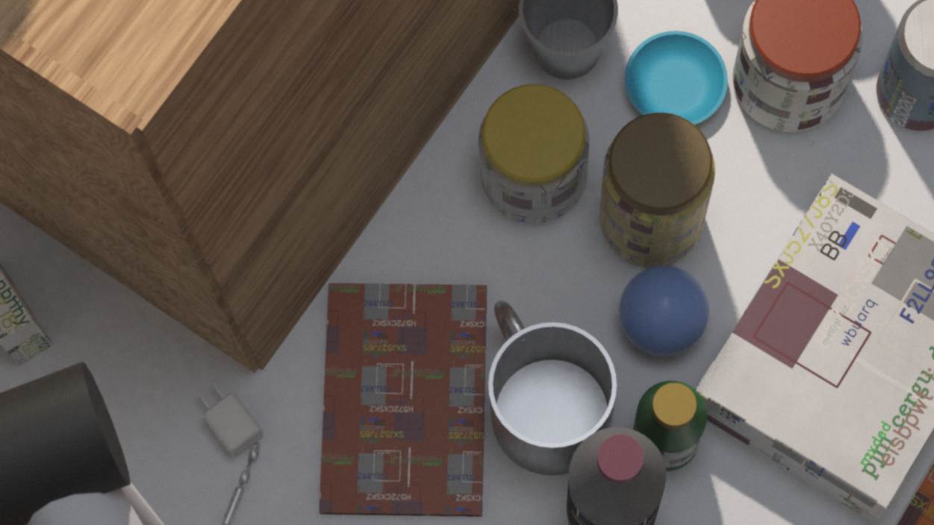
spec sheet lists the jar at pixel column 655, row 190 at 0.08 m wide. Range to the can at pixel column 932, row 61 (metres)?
The camera is 1.71 m from the can at pixel column 932, row 61.

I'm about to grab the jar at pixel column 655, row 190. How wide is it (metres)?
I'll go with the given 0.08 m.

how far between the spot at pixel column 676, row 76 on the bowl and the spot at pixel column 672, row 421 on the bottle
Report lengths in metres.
It comes to 0.33 m.

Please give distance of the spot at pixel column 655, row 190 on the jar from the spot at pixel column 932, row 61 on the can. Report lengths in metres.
It comes to 0.24 m.

